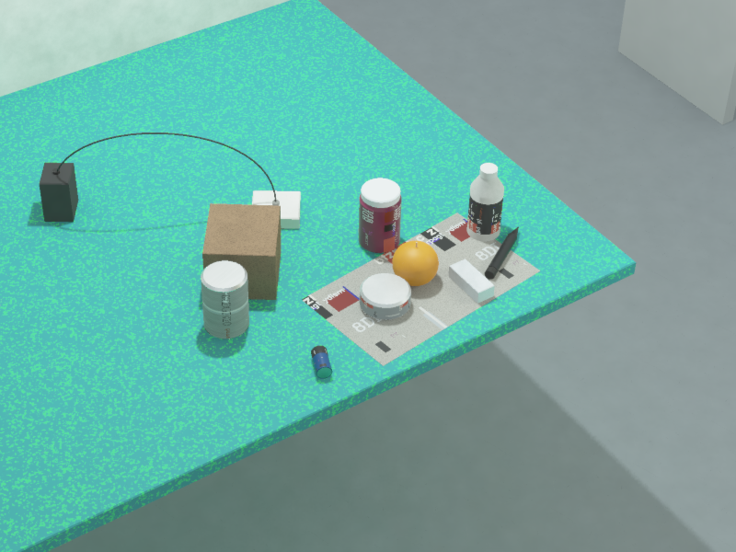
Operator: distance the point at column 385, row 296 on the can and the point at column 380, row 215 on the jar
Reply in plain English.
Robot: My estimate is 0.15 meters.
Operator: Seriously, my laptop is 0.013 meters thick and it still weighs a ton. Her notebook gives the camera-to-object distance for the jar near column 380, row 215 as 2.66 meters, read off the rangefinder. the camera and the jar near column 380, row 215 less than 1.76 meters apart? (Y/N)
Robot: N
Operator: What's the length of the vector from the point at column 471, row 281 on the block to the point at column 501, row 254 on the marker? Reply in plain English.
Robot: Straight line: 0.1 meters.
